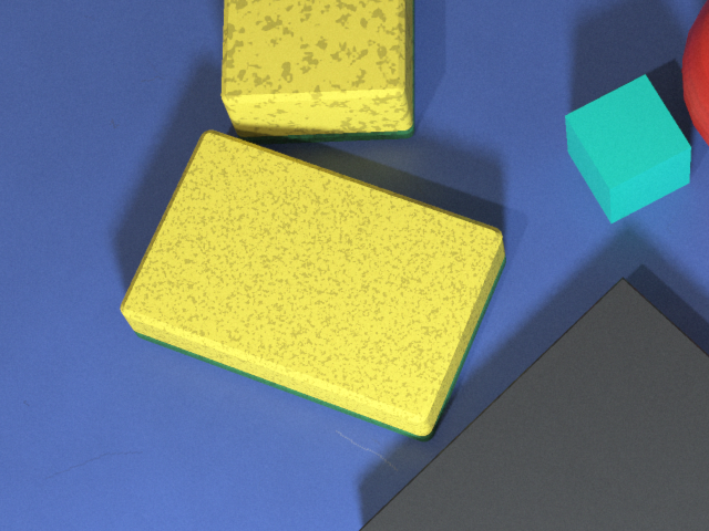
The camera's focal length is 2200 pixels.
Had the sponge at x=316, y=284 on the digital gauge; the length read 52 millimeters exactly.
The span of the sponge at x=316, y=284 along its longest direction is 52 millimeters.
